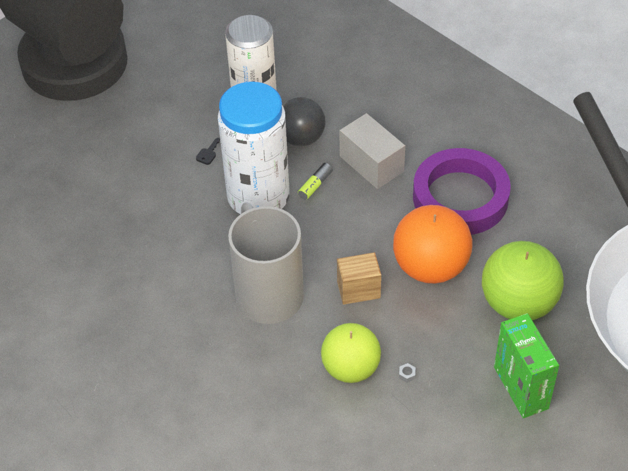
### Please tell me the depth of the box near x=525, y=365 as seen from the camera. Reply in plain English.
4 ft from the camera.

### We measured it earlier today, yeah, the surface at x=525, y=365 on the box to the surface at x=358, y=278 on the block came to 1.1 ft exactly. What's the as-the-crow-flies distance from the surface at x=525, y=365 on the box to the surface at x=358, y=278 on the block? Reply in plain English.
I'll go with the given 1.1 ft.

